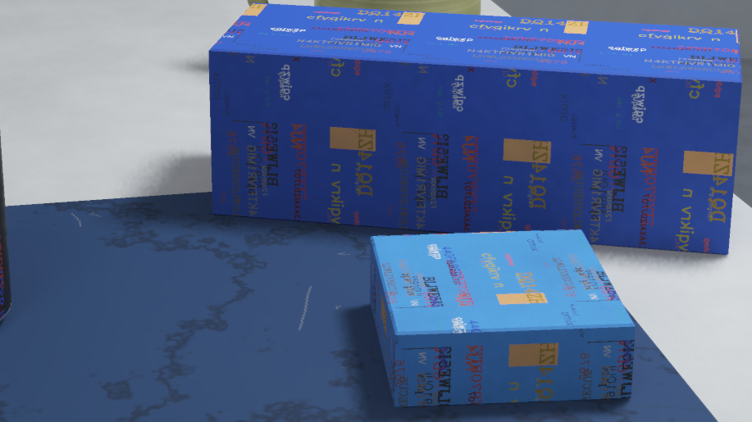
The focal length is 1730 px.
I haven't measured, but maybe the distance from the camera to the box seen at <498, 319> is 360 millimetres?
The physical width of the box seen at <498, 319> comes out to 89 millimetres.
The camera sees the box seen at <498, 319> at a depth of 561 millimetres.
